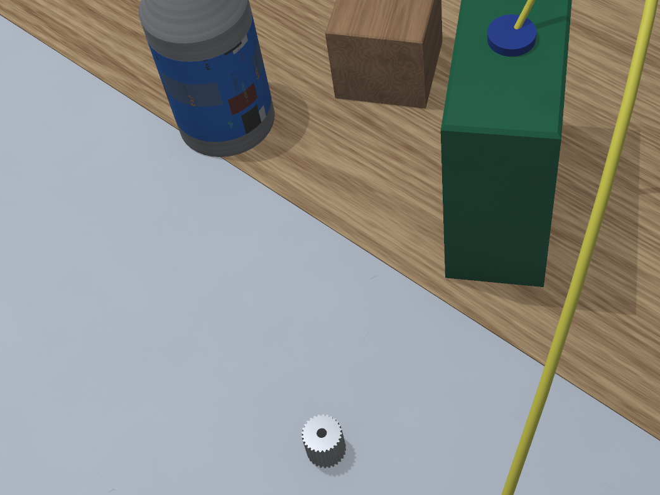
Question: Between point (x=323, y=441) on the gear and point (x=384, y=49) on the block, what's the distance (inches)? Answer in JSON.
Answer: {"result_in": 9.5}

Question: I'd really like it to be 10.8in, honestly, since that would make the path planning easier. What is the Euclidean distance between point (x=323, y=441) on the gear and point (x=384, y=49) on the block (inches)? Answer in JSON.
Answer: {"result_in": 9.5}

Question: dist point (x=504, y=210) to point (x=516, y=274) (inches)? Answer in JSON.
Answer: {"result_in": 2.4}

